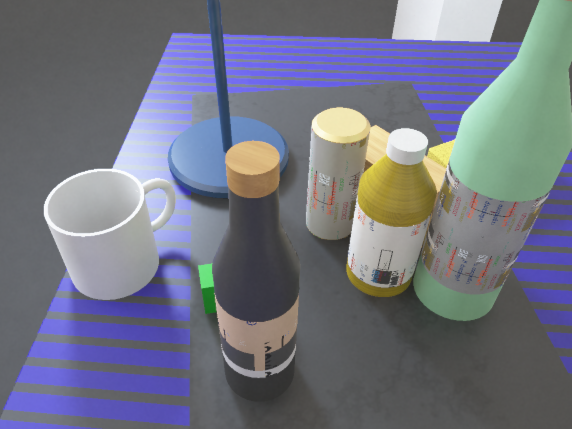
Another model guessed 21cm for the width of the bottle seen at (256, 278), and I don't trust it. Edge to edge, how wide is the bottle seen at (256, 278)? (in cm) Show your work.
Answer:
Distance ≈ 34.9 cm
Opposite edges: (212, 271), (299, 271)
Size in the image = 299 - 212 = 87 px
Focal length ≈ 530 px
Real size = distance * size in the image / focal length = 34.9 * 87 / 530 = 5.7 cm
